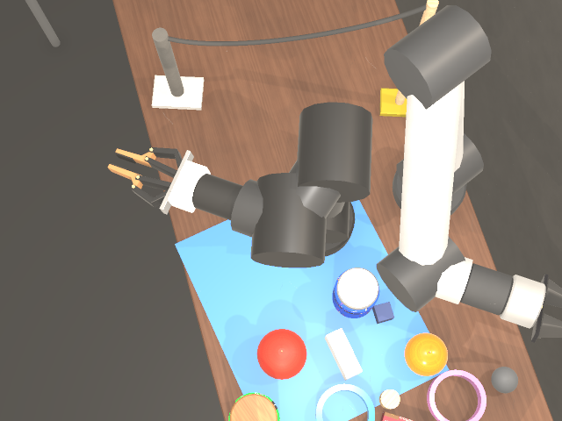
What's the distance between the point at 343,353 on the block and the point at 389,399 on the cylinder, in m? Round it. The Euclidean distance from the point at 343,353 on the block to the point at 389,399 on the cylinder measures 0.1 m.
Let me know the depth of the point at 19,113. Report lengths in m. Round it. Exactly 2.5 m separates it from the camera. The camera sees the point at 19,113 at a depth of 2.5 m.
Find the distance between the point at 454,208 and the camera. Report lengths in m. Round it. The camera sees the point at 454,208 at a depth of 1.38 m.
